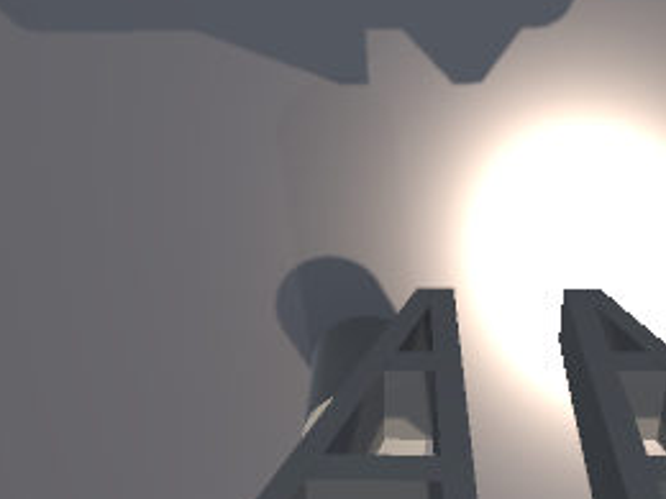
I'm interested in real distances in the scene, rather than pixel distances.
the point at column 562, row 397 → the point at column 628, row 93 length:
6 centimetres
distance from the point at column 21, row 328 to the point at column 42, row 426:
2.1 centimetres
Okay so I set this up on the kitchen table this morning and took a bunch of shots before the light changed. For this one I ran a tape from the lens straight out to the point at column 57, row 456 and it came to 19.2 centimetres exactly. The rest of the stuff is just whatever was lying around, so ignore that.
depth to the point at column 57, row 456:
19.2 centimetres
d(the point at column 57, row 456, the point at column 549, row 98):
11.7 centimetres
